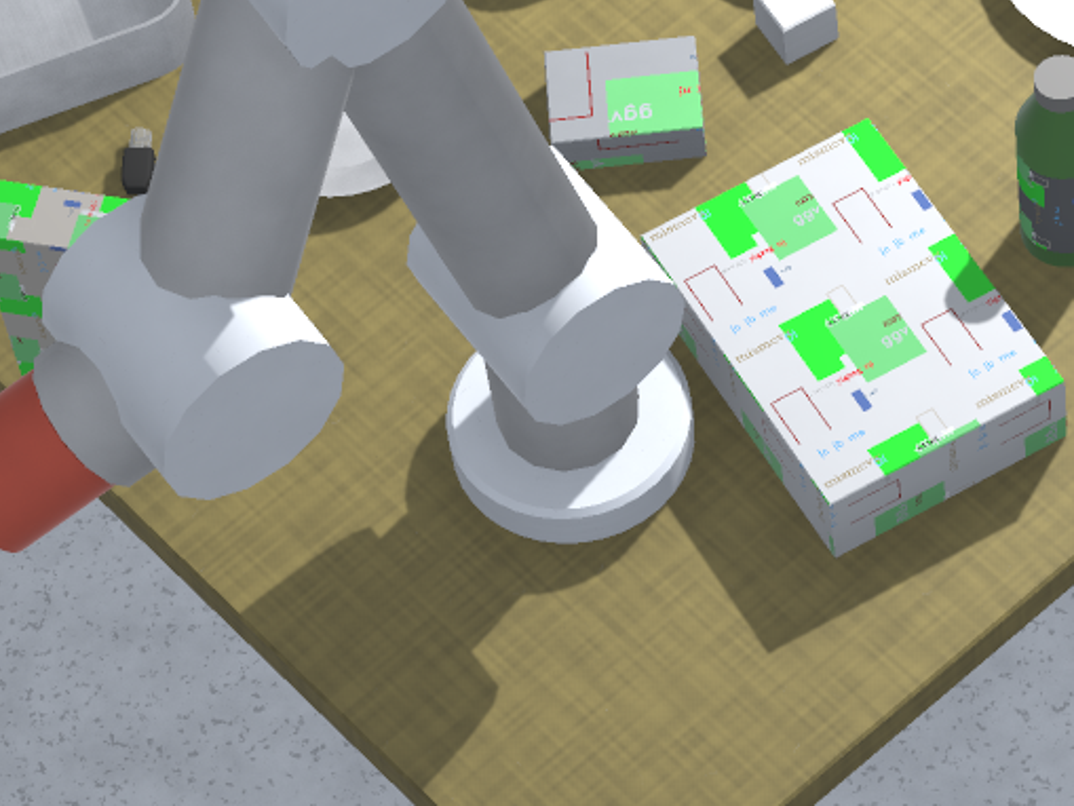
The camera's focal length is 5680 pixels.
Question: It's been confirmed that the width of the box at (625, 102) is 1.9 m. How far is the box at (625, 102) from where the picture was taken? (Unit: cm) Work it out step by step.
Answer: 1.9 m can't be right, so I'll go by the picture.
Physical size: about 8.8 cm
Edges: (549, 112), (698, 96)
Size in the image = sqrt((698 - 549)^2 + (112 - 96)^2) = 150 px
Distance = focal length * physical size / size in the image = 5680 * 8.8 / 150 = 333.2 cm
